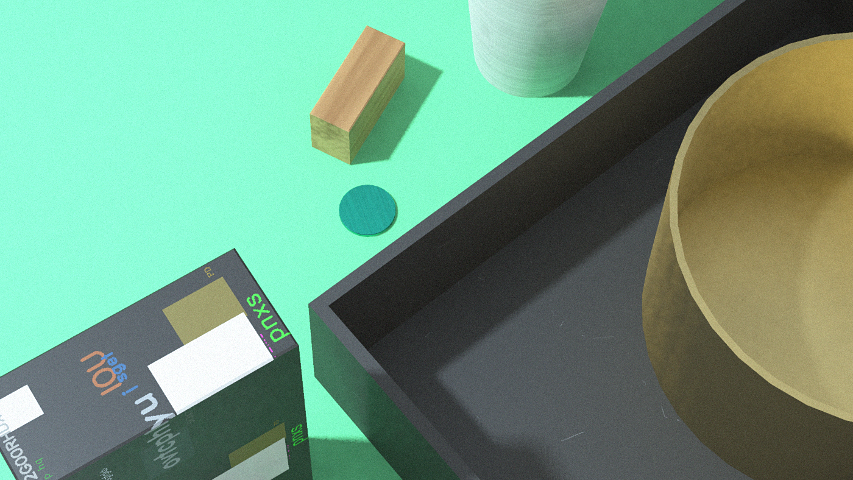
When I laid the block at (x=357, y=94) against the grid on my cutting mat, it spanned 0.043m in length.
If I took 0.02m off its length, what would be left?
0.023m
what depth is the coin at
approximately 0.553m
